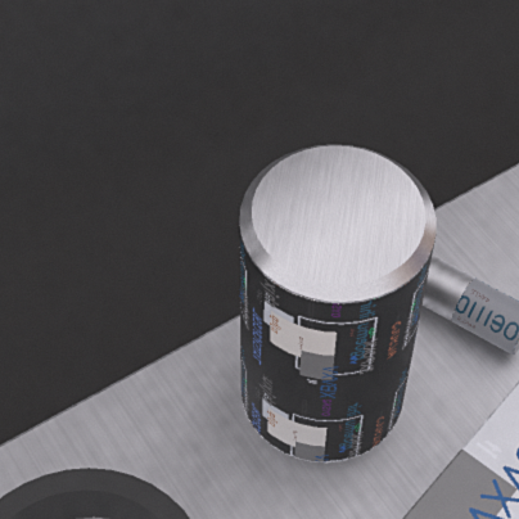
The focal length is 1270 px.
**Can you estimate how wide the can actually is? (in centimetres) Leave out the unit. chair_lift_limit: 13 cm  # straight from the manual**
6.3

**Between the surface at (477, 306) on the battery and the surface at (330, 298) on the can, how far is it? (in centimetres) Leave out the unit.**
13.5

